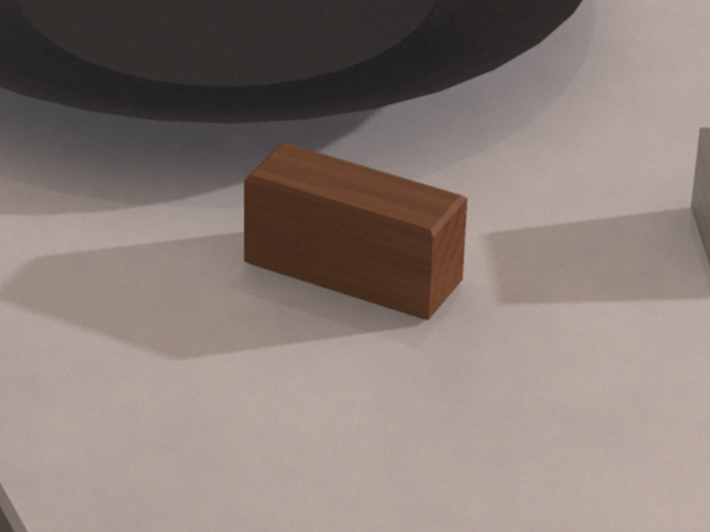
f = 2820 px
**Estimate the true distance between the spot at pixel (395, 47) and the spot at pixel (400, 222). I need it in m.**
0.119 metres.

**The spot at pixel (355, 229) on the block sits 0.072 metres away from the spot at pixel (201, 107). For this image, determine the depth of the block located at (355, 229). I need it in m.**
0.67 metres.

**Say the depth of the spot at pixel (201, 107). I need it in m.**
0.721 metres.

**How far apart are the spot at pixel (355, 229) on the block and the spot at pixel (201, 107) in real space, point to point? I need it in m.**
0.072 metres.

